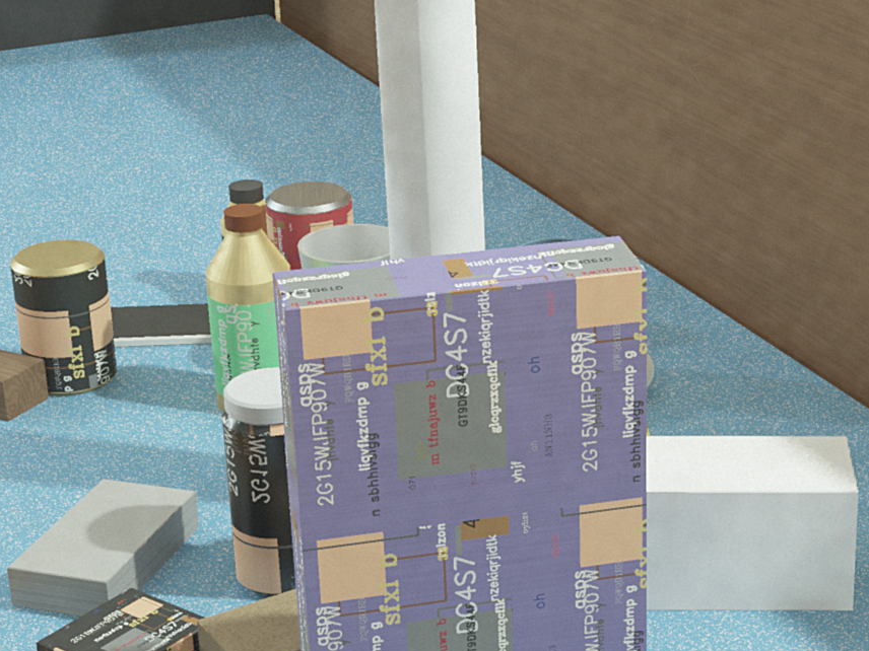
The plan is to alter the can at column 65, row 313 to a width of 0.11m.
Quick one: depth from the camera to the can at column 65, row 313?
roughly 1.67m
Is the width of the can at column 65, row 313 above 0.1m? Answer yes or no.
no
